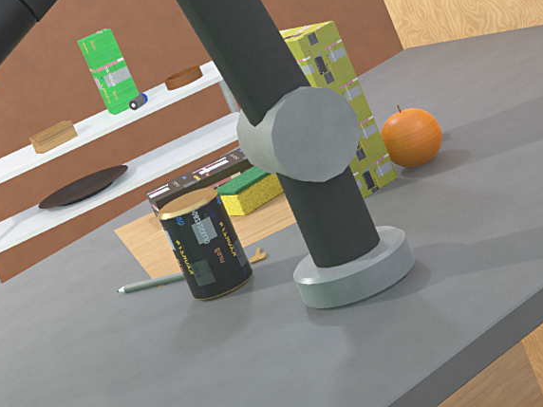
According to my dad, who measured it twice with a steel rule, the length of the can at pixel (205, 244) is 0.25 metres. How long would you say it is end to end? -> The overall length of the can at pixel (205, 244) works out to 0.25 metres.
